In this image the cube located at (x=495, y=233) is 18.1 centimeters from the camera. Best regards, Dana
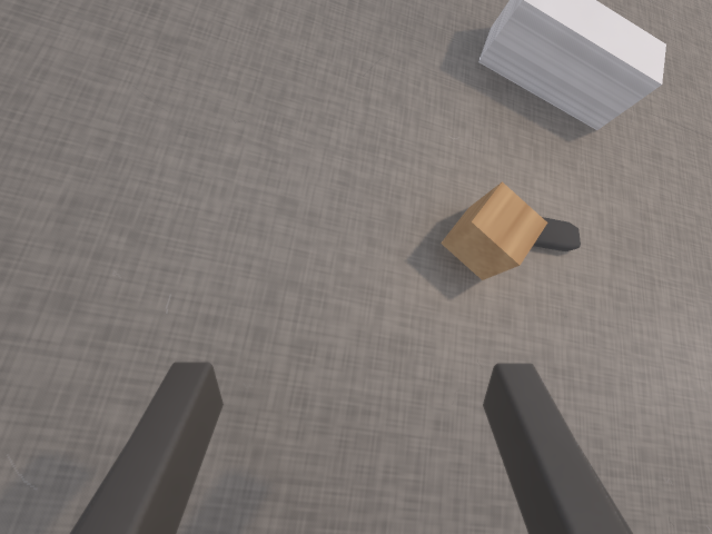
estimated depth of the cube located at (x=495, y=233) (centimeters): 18.1
